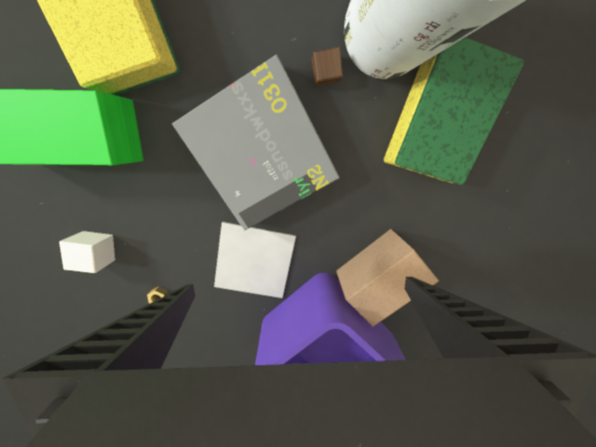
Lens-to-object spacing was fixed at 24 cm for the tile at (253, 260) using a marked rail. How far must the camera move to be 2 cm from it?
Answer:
22 cm
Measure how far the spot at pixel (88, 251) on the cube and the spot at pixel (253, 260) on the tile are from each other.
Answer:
About 13.8 cm
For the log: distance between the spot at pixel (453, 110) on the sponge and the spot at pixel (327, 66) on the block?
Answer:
About 9.4 cm
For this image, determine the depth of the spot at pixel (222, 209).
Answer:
About 22.6 cm
